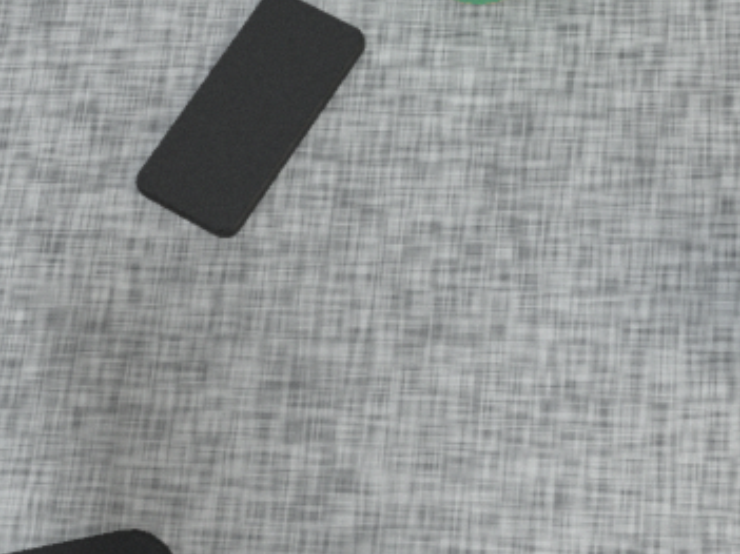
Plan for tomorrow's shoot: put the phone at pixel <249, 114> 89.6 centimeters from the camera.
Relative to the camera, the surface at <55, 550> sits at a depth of 101.8 centimeters.
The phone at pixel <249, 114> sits 109.5 centimeters from the camera.
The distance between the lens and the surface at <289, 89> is 109.6 centimeters.
